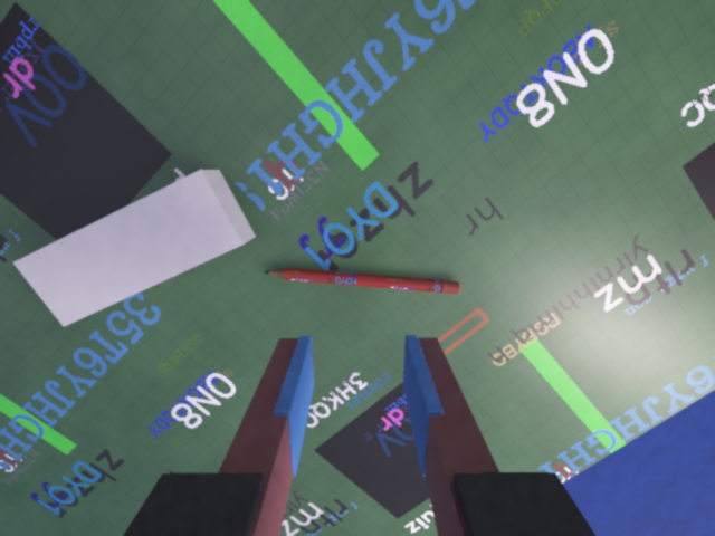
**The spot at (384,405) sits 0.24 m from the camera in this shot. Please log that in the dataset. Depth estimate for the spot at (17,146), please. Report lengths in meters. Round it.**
0.19 m.

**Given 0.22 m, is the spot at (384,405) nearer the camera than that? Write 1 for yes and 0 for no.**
0

